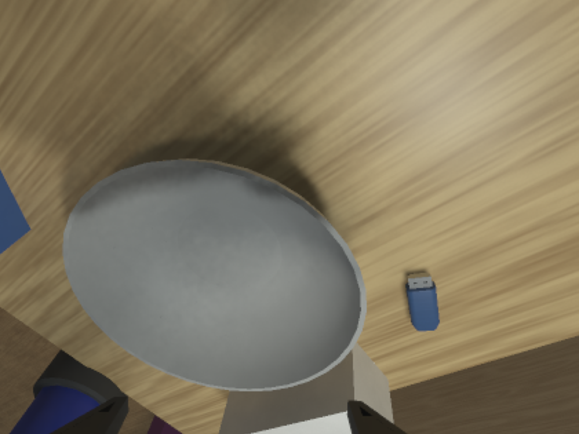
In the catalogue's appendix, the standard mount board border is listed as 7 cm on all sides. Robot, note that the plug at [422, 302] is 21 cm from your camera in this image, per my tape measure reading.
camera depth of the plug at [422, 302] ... 21 cm
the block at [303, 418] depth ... 22 cm
